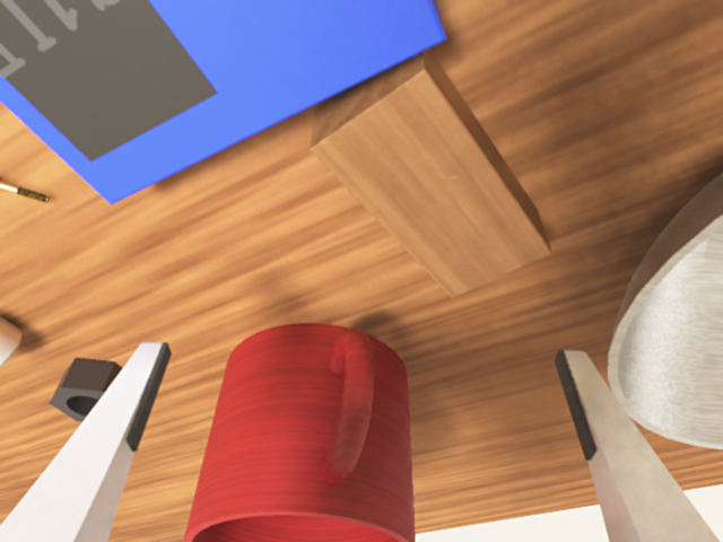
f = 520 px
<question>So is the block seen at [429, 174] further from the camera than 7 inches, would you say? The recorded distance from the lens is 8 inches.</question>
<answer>Yep.</answer>
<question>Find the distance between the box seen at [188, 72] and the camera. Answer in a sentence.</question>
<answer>The depth is 7 inches.</answer>
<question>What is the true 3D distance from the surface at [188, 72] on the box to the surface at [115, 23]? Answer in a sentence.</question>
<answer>It comes to 1 inch.</answer>
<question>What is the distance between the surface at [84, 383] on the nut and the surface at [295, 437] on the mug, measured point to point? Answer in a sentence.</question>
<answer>I get 6 inches.</answer>
